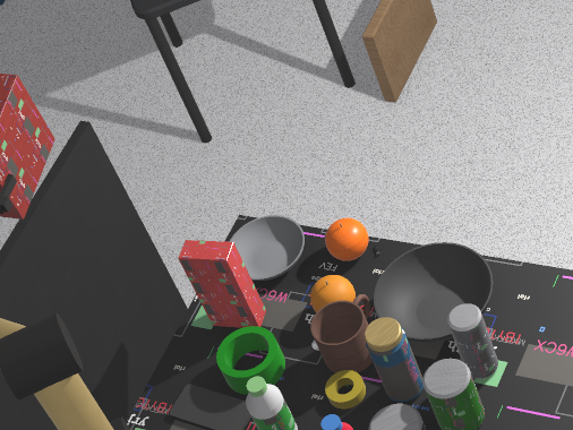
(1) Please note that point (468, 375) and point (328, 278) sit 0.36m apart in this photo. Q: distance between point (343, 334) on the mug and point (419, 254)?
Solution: 0.18m
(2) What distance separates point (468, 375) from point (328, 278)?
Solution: 0.36m
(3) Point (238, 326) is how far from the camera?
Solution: 3.33m
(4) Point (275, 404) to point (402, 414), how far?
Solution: 0.2m
